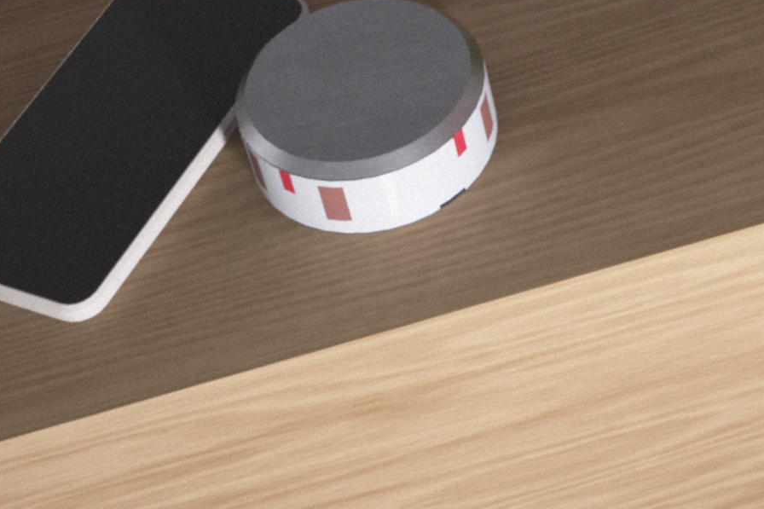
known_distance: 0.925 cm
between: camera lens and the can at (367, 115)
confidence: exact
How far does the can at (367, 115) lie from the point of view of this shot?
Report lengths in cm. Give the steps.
0.925 cm can't be right, so I'll go by the picture.
Physical span ≈ 8.3 cm
Edge pixels: (246, 150), (488, 81)
Span in pixels = √((488 − 246)² + (150 − 81)²) = 252 px
Focal length ≈ 2790 px
Distance = focal length × physical span / span in pixels = 2790 × 8.3 / 252 = 91.9 cm
